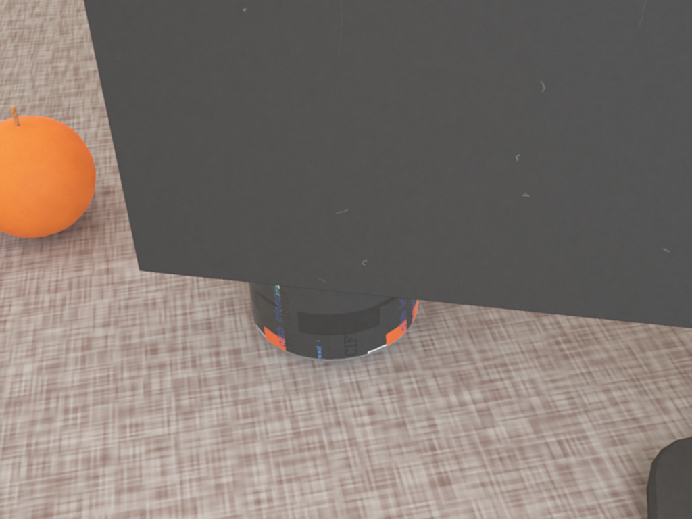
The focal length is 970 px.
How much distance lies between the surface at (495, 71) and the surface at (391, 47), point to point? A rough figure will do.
Somewhere around 2cm.
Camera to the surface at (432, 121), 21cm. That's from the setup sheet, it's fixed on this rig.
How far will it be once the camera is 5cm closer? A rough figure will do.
It works out to 16cm.
